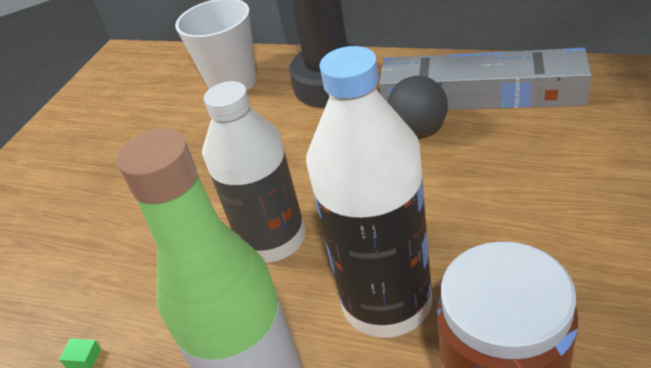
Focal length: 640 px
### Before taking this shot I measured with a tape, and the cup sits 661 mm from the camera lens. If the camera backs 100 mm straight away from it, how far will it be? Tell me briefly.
That would be 761 mm.

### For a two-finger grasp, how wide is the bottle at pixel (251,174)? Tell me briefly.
56 mm wide.

